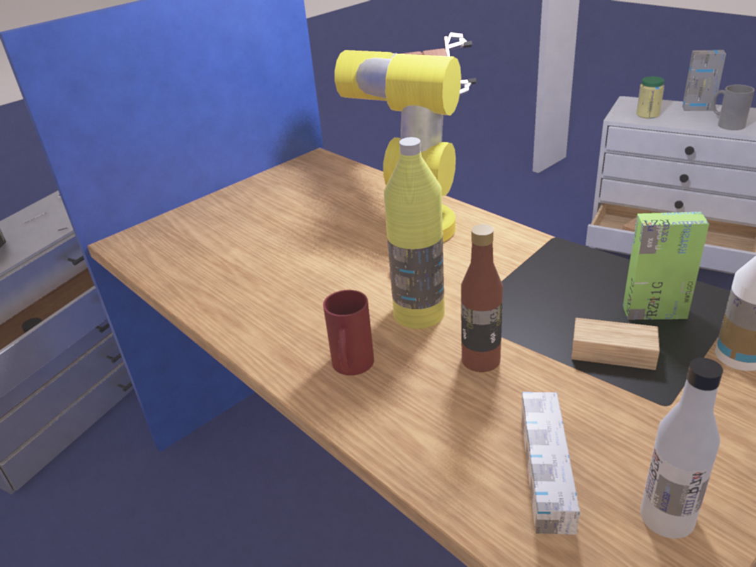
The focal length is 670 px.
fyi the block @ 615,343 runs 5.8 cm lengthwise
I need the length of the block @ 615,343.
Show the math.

Actual span ≈ 5.8 cm (your figure)
There's nothing to calculate: the length is 5.8 cm.
